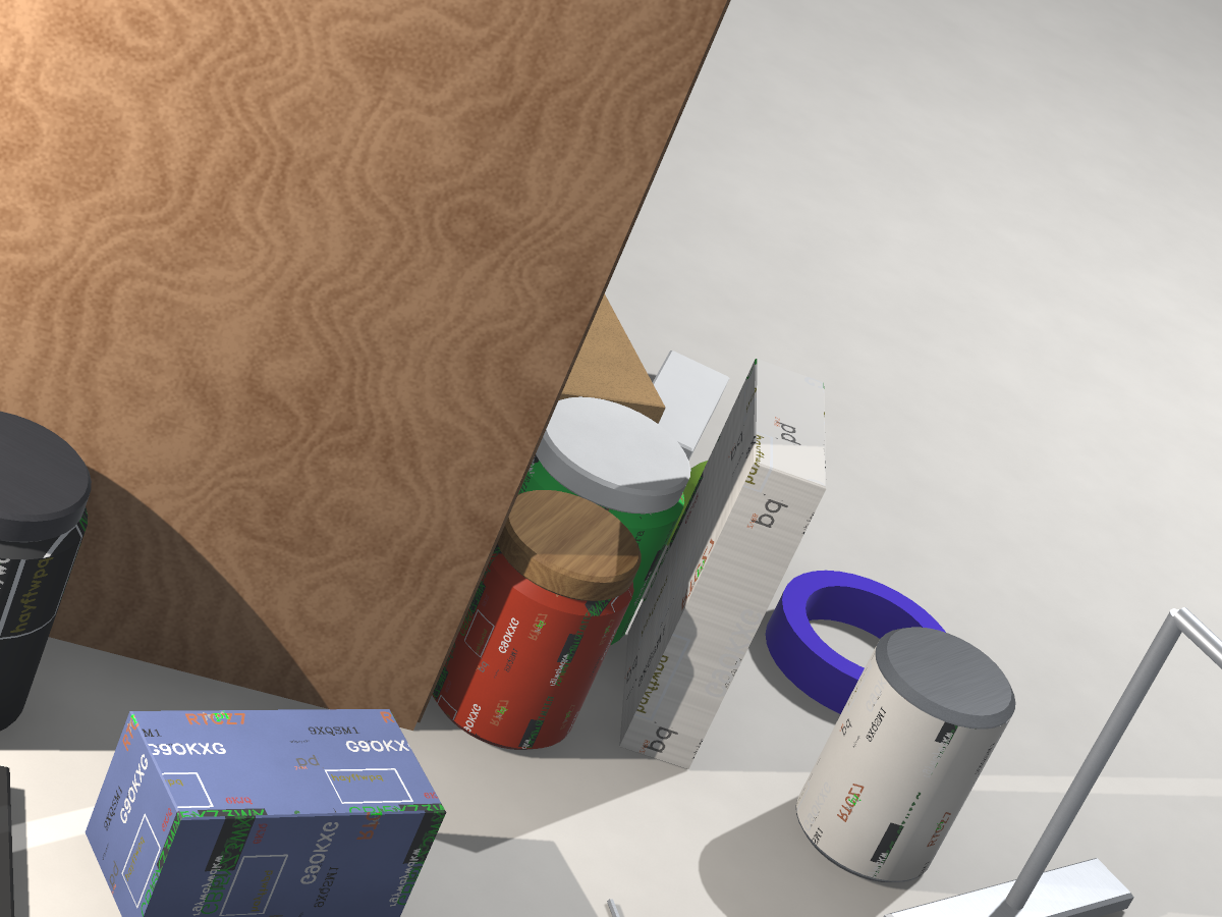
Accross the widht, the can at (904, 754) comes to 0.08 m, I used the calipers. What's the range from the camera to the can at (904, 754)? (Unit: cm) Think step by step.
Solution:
Real size ≈ 8.0 cm (your figure)
Edges: (838, 719), (969, 790)
Size in the image = sqrt((969 - 838)^2 + (790 - 719)^2) = 149 px
Focal length ≈ 3210 px
Depth = focal length * real size / size in the image = 3210 * 8.0 / 149 = 172.3 cm
